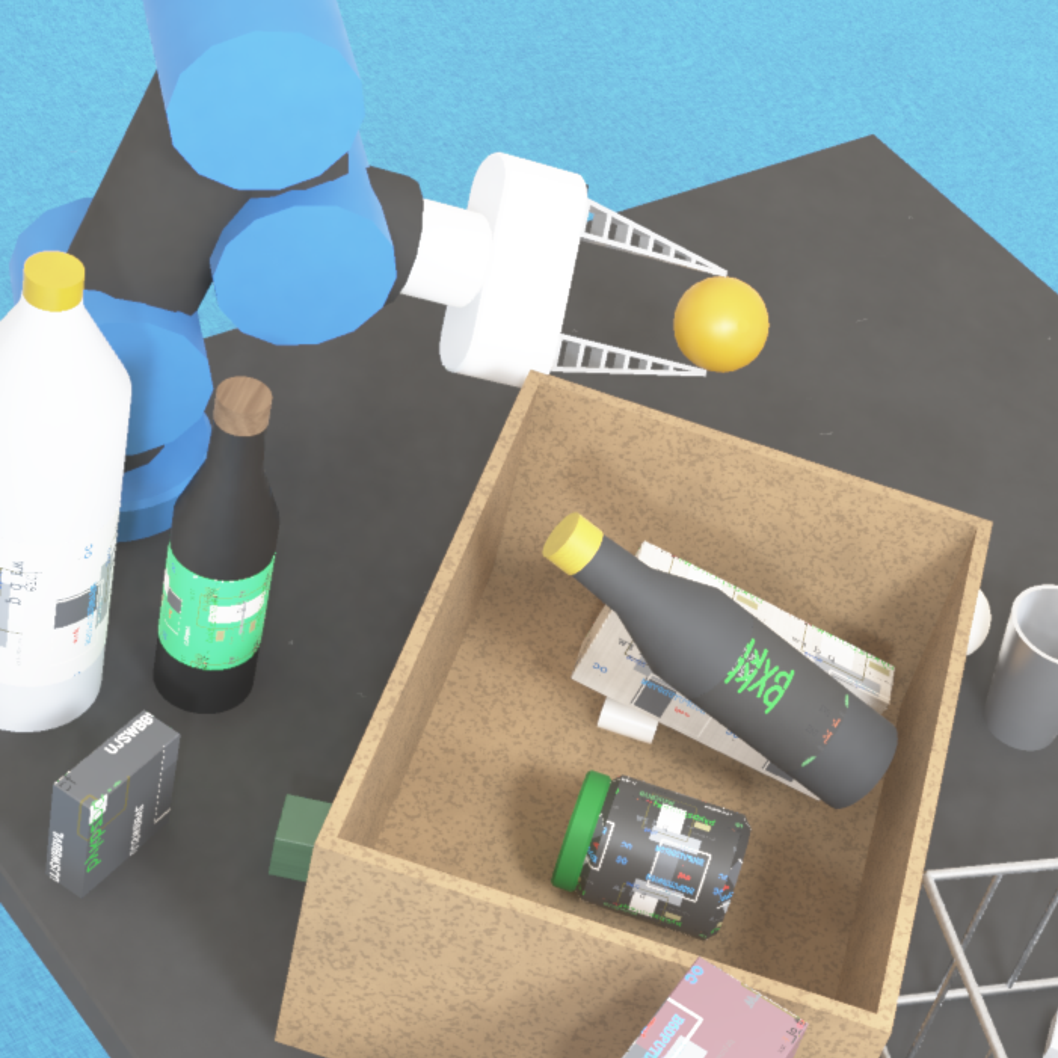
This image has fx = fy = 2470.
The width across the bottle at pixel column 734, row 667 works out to 0.06 m.
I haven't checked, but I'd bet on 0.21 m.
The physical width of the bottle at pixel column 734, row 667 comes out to 0.06 m.
